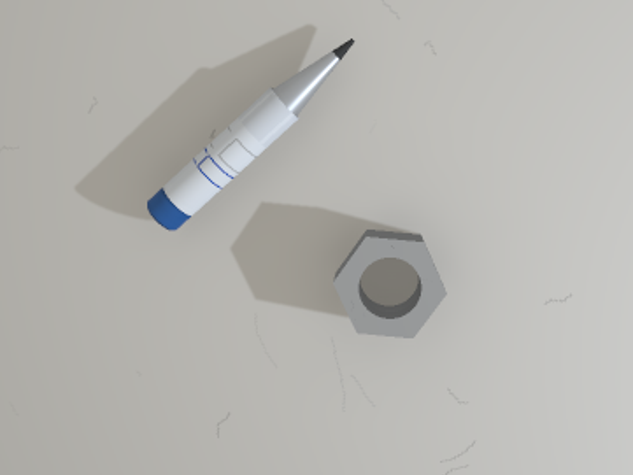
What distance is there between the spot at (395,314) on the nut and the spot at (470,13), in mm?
100

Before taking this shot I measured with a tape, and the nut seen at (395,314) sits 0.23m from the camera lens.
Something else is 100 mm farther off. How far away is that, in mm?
330

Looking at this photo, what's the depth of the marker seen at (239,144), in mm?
225

